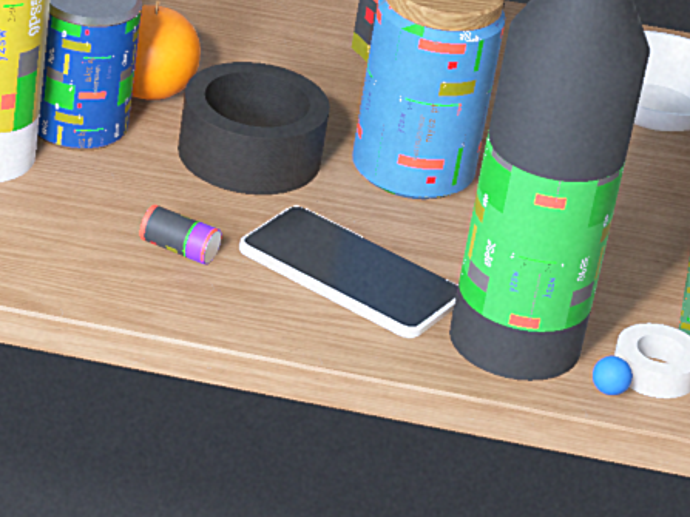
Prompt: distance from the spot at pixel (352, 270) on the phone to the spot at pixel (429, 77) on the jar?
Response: Somewhere around 0.15 m.

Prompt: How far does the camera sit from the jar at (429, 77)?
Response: The camera is 1.94 m from the jar at (429, 77).

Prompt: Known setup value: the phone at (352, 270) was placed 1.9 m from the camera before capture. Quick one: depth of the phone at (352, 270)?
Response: Using the given value, 1.9 m.

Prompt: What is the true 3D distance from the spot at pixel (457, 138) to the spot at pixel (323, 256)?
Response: It comes to 0.14 m.

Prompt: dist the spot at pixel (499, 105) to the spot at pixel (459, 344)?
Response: I get 0.18 m.

